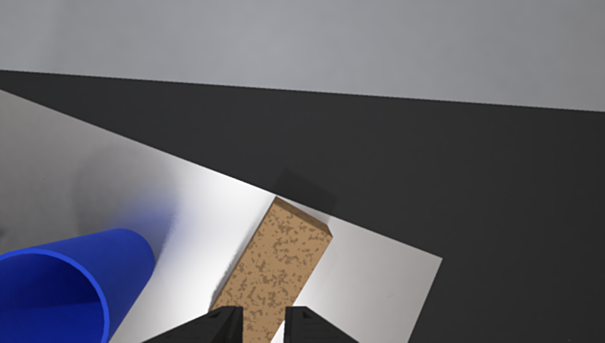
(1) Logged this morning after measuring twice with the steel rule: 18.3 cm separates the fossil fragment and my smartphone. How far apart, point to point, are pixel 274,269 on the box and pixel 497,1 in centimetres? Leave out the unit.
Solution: 103.2
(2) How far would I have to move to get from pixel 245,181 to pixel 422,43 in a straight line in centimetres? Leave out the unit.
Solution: 82.7
